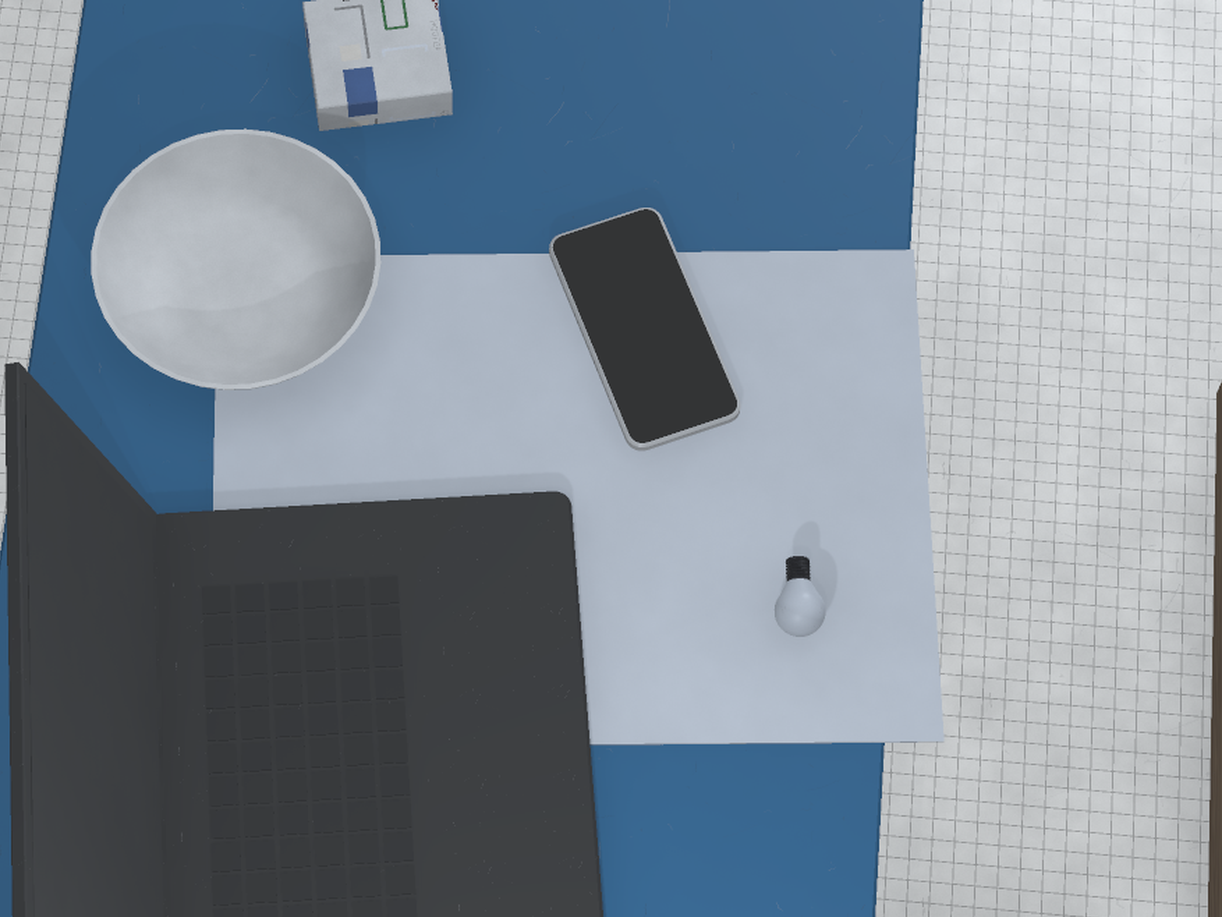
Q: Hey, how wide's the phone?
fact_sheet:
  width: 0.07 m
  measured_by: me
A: 0.07 m
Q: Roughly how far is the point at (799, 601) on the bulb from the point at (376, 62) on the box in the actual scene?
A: 0.42 m
